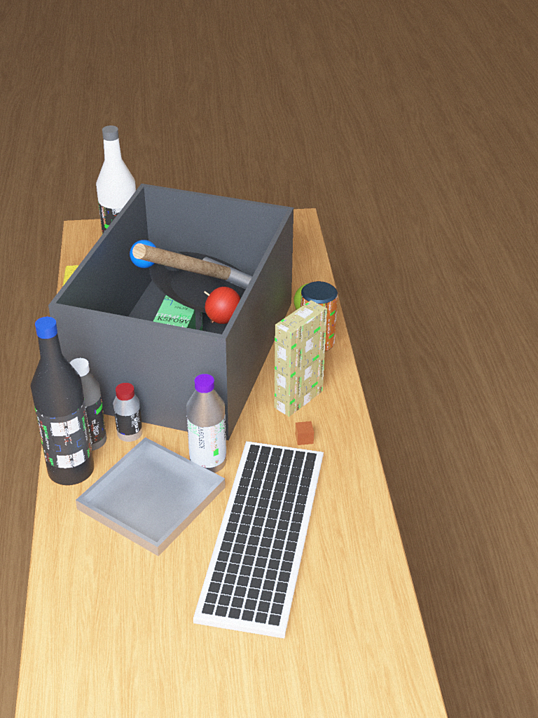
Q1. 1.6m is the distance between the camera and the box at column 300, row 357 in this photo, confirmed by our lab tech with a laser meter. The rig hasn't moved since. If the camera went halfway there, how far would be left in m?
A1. 0.8m

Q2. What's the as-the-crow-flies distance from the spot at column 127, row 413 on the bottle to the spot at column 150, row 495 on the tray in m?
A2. 0.14m

